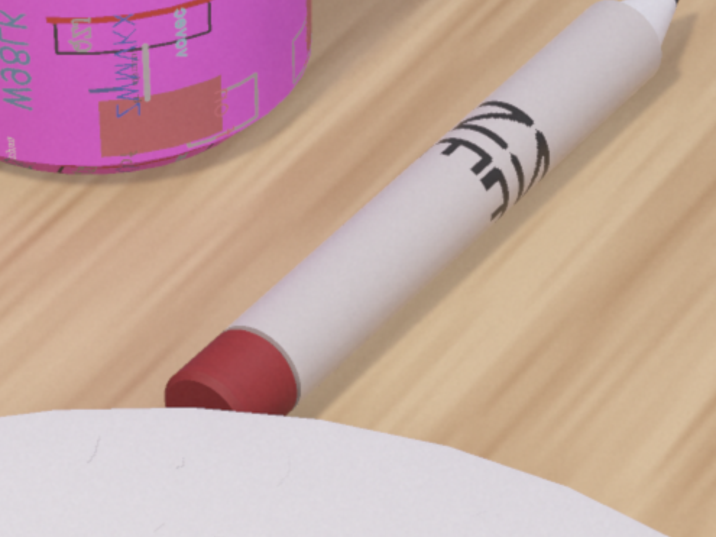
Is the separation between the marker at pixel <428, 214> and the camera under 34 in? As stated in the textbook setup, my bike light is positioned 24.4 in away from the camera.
yes
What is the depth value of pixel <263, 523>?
22.2 in
